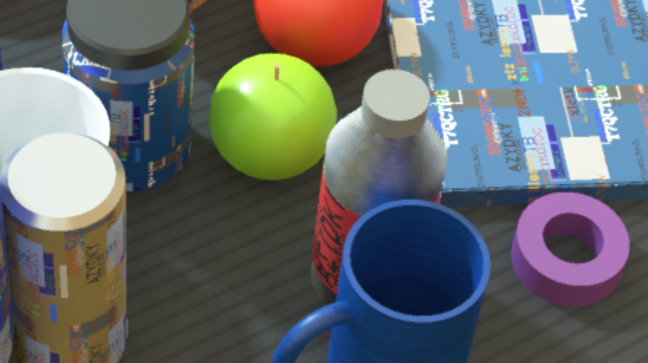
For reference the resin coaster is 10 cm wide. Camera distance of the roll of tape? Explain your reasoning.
Real span ~ 5.8 cm
Opposite edges: (515, 234), (625, 264)
Apparent span = sqrt((625 - 515)**2 + (264 - 234)**2) = 114 px
Focal length ~ 1770 px
Distance from the camera = focal length * real span / apparent span = 1770 * 5.8 / 114 = 90.1 cm
